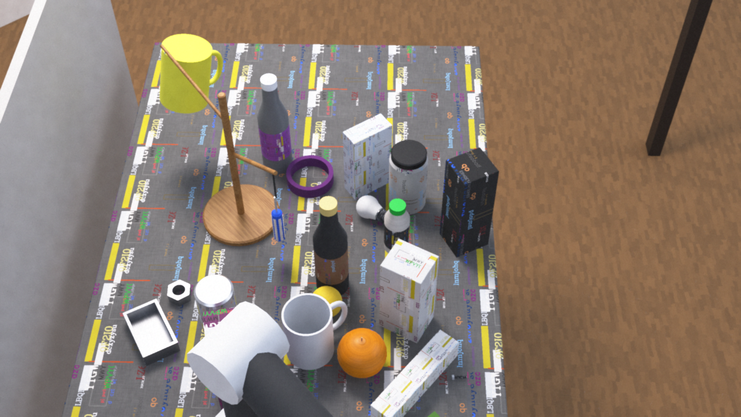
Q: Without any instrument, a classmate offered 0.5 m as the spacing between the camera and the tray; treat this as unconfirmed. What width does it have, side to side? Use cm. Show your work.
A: Distance ≈ 168.9 cm
Edge pixels: (134, 339), (168, 324)
Span in the image = √((168 − 134)² + (339 − 324)²) = 37 px
Focal length ≈ 960 px
Physical span = distance × span in the image ÷ focal length = 168.9 × 37 ÷ 960 = 6.5 cm
